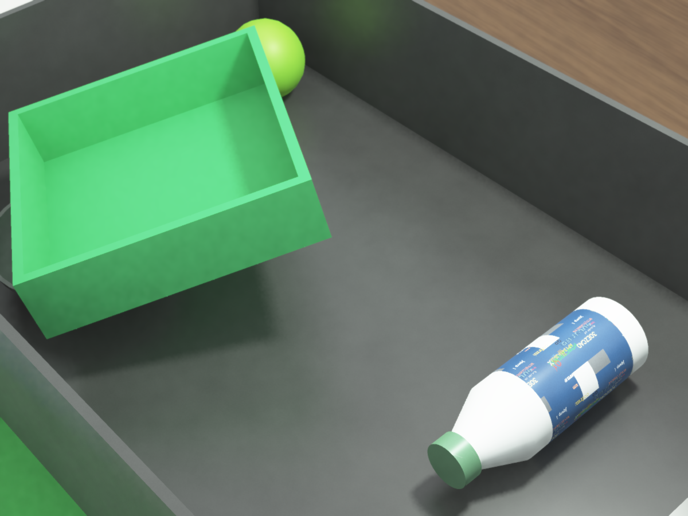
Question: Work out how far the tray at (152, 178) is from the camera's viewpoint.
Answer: Measured from the camera, the tray at (152, 178) is 78.5 cm away.

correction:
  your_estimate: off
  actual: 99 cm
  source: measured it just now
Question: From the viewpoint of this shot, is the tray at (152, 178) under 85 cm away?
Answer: Nope

